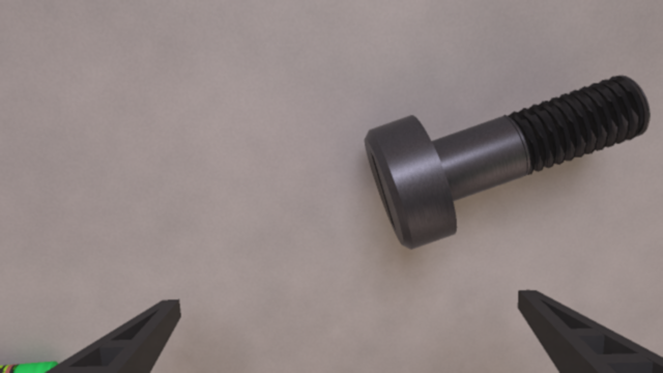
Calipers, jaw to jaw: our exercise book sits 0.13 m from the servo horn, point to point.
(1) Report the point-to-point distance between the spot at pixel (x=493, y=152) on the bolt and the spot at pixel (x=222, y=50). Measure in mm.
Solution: 83mm
